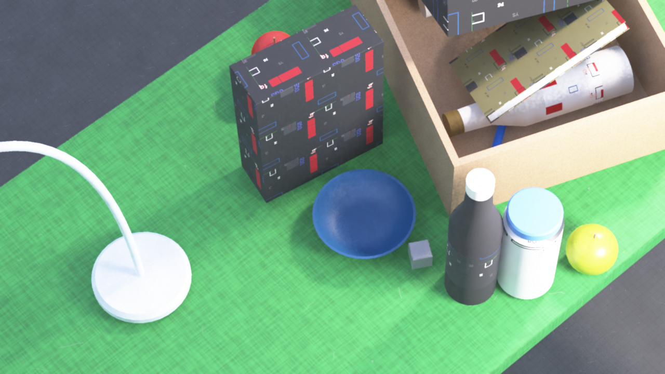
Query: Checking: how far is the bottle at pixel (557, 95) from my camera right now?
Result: 206cm from the camera.
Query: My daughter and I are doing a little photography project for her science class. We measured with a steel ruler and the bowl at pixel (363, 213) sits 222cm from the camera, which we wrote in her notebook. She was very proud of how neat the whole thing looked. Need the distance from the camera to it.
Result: The answer is 222cm.
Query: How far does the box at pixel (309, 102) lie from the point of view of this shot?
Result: The depth is 210cm.
